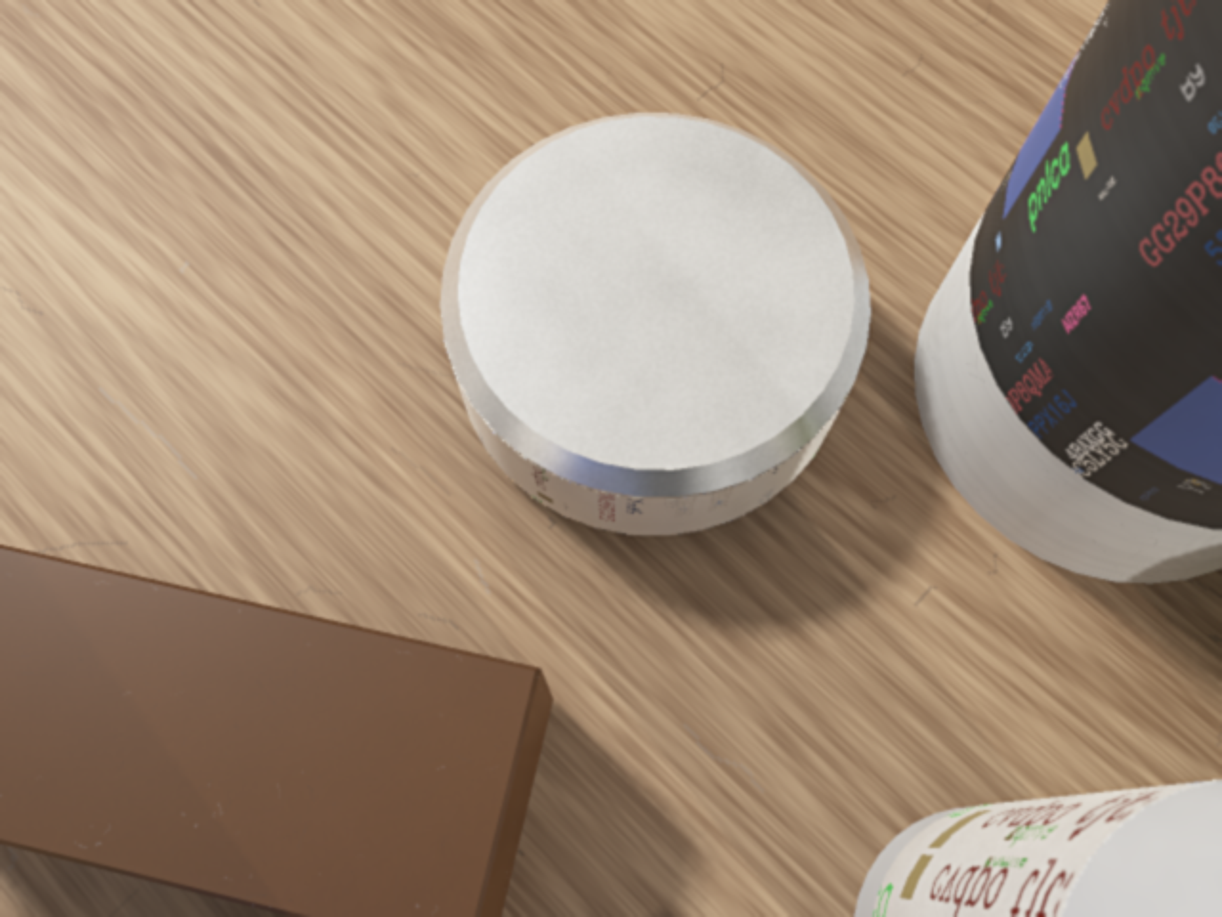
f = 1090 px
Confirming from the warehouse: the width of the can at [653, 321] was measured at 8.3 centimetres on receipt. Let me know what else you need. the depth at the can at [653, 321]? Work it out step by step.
True span = 8.3 cm (as stated)
Edge pixels: (459, 226), (835, 413)
Span in pixels = √((835 − 459)² + (413 − 226)²) = 420 px
Distance from the camera = focal length × true span ÷ span in pixels = 1090 × 8.3 ÷ 420 = 21.5 cm
